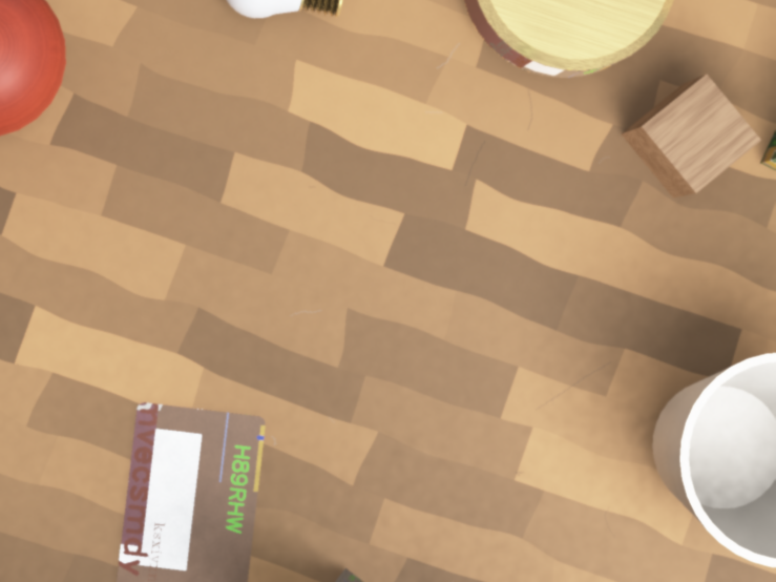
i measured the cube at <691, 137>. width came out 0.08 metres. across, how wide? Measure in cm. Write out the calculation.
Physical size = 8.0 cm (as stated)
So the width is 8.0 cm.
